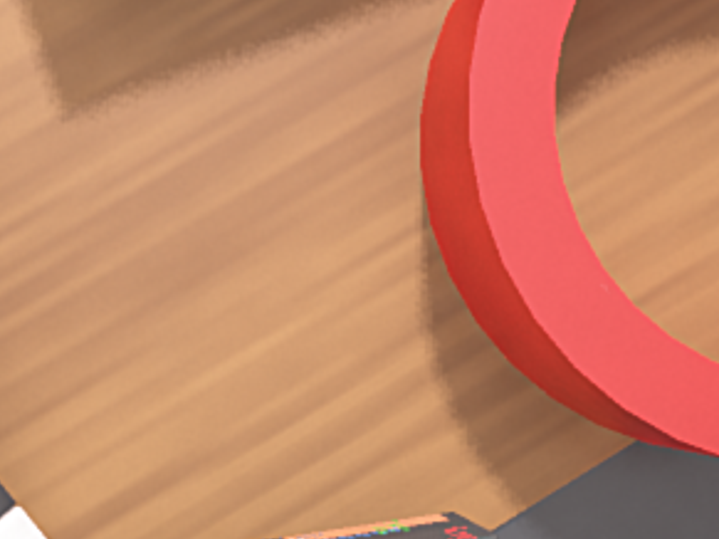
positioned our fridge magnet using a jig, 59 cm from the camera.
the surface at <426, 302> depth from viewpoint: 17 cm.
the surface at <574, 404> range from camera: 16 cm.
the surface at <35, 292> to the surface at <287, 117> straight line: 5 cm.
